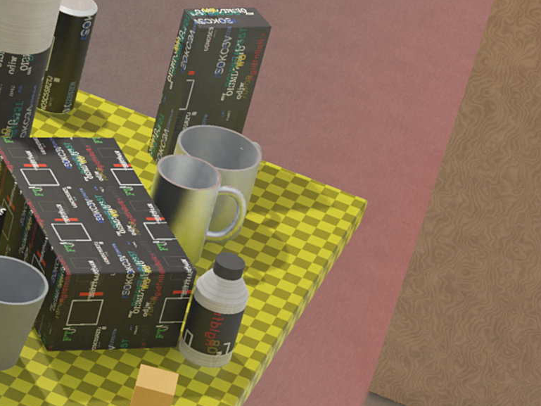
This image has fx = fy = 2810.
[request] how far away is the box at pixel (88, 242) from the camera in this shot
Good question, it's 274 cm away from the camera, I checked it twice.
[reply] 274 cm.
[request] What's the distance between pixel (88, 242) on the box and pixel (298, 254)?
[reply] 33 cm.
